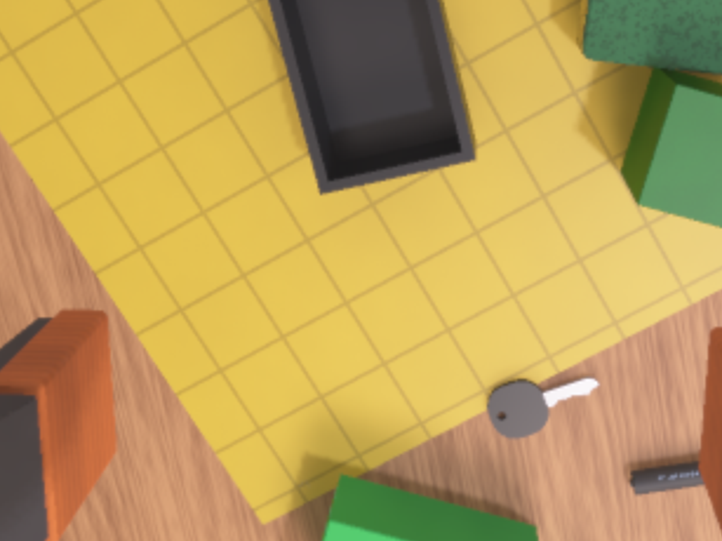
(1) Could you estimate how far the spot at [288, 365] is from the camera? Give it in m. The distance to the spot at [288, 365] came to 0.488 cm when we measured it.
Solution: 0.488 cm can't be right. It looks like about 0.488 metres.
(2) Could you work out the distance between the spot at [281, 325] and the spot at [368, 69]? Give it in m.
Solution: 0.118 metres.
